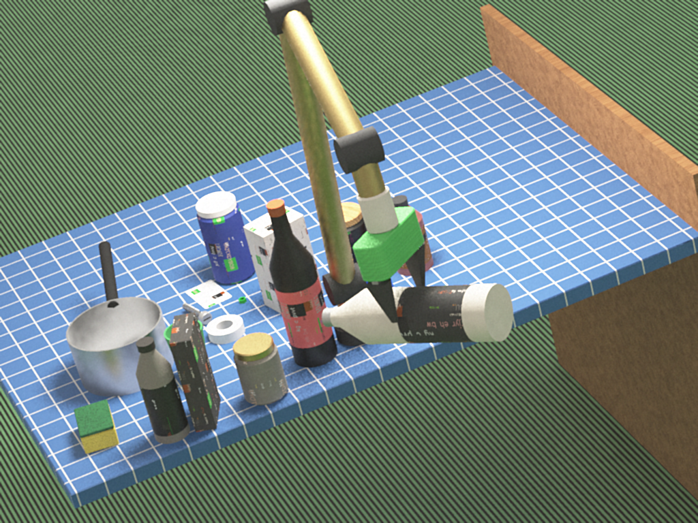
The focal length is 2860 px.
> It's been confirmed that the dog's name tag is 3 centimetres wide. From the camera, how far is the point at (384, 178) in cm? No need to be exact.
~535 centimetres
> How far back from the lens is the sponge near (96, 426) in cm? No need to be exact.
~475 centimetres
